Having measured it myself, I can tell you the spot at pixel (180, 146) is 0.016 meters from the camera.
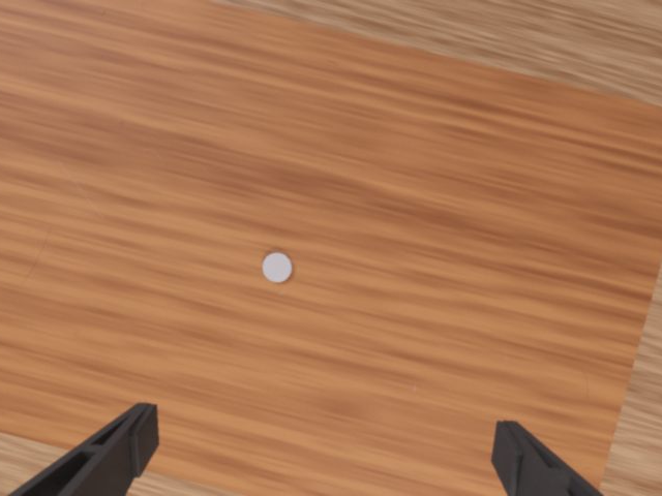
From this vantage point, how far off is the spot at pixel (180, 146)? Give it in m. I think there's been a mix-up: it looks like 0.275 meters, not 0.016 meters.
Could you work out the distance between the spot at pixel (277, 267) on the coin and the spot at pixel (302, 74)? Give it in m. 0.12 meters.
